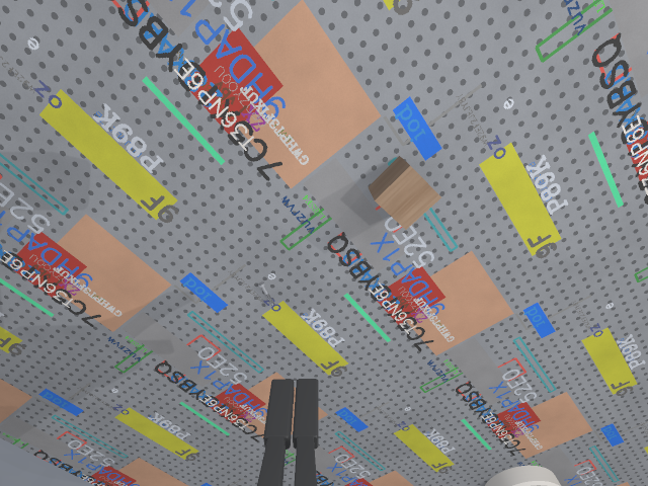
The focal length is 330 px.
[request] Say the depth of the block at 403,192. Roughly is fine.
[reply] Around 0.21 m
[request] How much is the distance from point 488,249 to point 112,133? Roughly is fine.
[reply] Around 0.29 m
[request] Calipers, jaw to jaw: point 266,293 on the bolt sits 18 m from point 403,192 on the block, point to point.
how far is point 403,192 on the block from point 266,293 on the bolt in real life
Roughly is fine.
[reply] Roughly 0.14 m. The 18 m figure must have the wrong number or unit.
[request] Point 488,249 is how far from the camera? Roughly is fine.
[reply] Around 0.26 m
